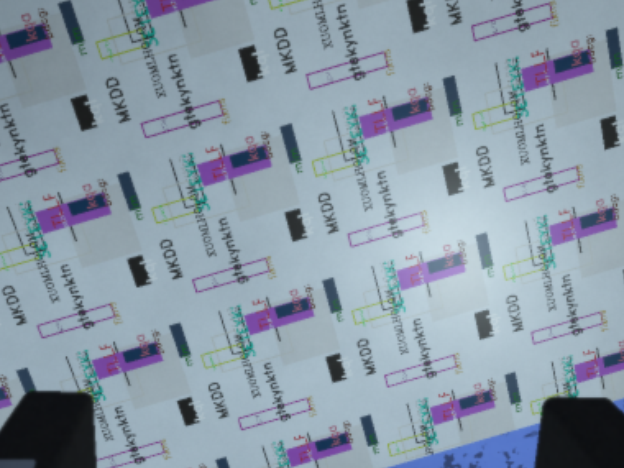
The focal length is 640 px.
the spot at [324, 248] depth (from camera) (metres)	0.219
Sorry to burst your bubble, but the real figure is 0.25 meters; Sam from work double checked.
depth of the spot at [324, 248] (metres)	0.25
